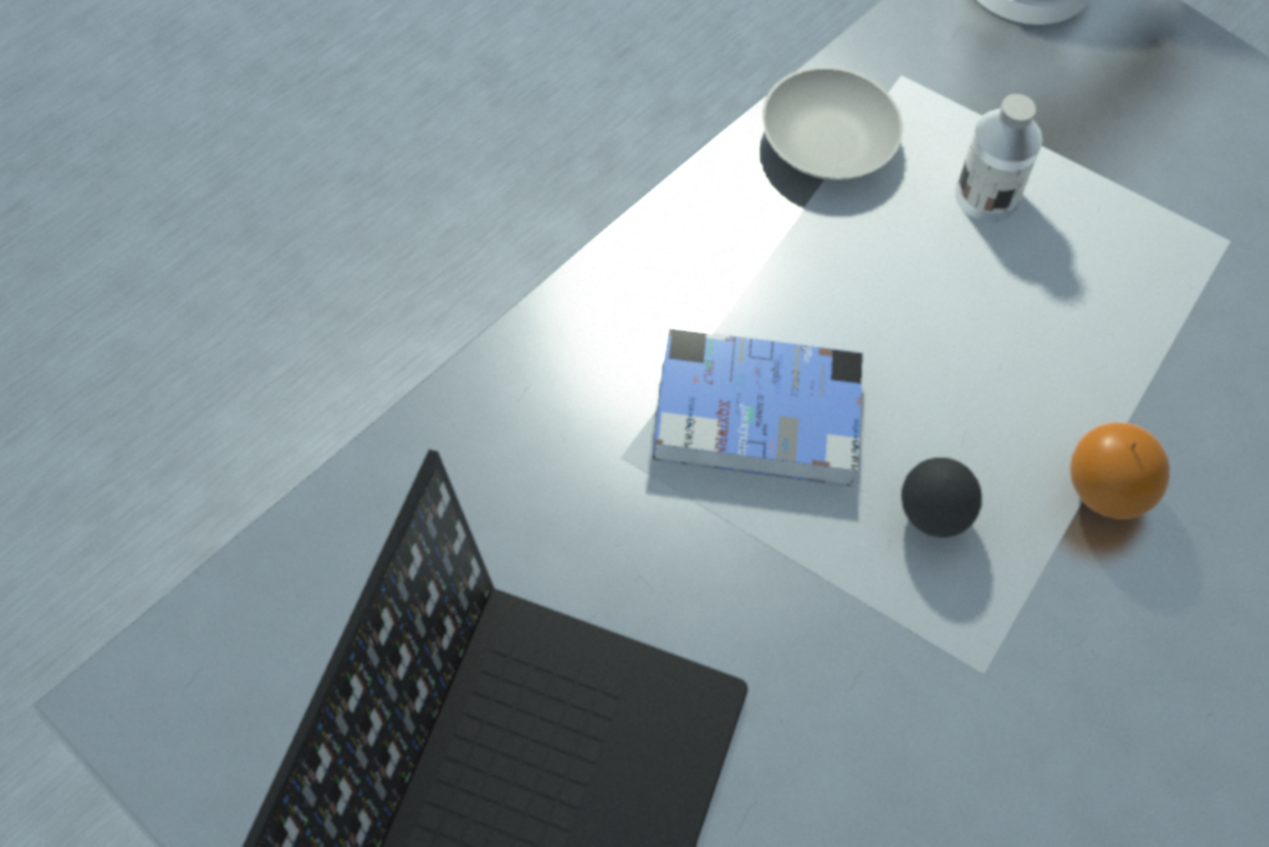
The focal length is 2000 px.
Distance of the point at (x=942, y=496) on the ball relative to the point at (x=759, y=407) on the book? 18 centimeters.
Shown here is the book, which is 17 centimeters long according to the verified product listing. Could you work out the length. 17 centimeters.
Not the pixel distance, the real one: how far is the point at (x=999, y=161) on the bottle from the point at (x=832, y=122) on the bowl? 19 centimeters.
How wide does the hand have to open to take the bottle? 6 centimeters.
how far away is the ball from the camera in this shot 163 centimeters.
